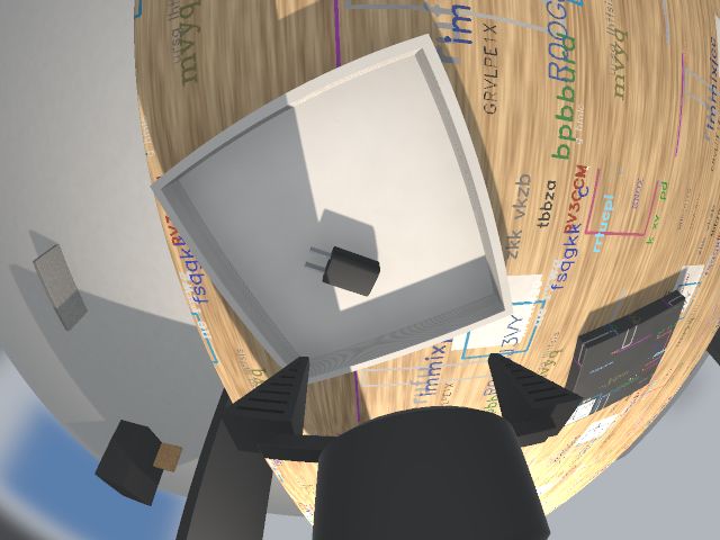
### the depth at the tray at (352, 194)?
0.2 m

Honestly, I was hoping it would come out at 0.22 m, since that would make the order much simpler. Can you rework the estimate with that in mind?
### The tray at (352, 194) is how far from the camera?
0.2 m

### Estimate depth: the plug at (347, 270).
0.209 m

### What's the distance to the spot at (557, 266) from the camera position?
0.232 m

